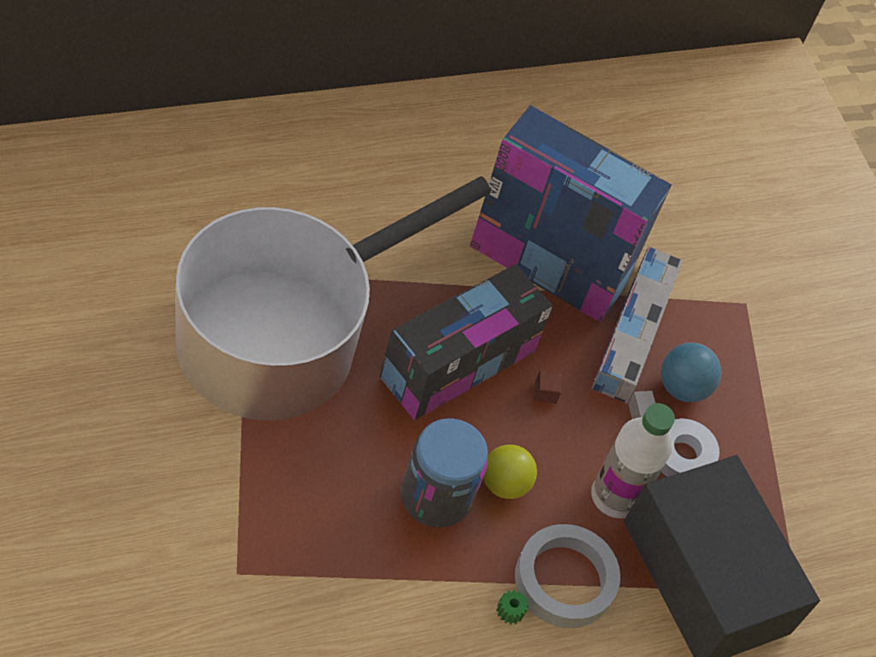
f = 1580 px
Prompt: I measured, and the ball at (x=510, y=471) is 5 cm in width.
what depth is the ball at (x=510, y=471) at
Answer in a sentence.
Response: That's 158 cm.

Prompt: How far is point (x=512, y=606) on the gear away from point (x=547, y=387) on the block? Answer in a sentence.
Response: I get 25 cm.

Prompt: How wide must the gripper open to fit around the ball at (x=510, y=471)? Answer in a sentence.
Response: No need to estimate: it's 5 cm.

